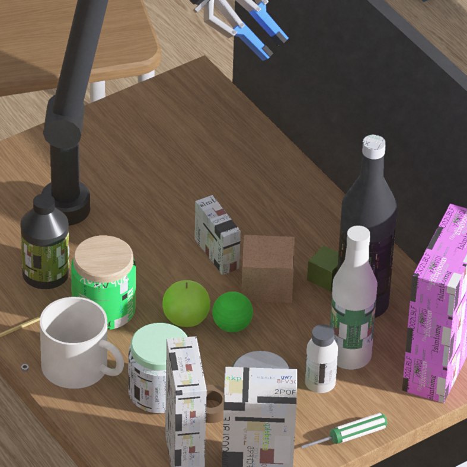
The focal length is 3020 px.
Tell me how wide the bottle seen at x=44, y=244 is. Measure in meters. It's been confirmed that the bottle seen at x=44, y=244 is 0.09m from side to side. 0.09m
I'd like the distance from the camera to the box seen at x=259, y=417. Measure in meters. 5.32m
